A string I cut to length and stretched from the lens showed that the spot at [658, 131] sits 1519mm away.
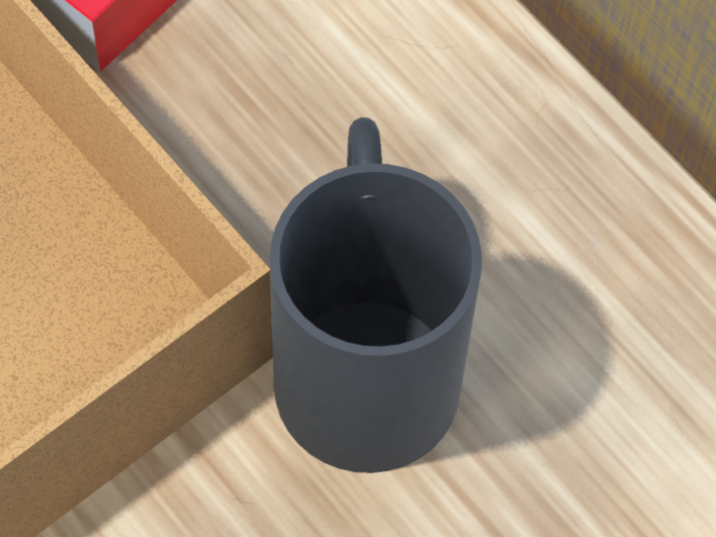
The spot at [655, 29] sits 1434mm from the camera.
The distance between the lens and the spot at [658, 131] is 1519mm.
